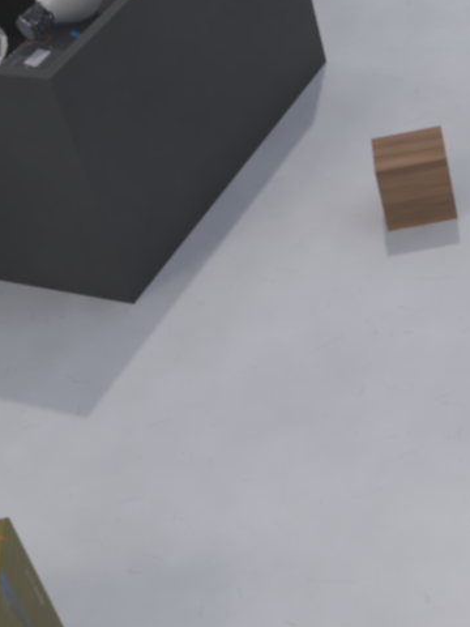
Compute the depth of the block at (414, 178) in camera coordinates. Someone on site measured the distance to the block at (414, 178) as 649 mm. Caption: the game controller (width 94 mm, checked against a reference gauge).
649 mm
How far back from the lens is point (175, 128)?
679 mm
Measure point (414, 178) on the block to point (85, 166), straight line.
142 mm
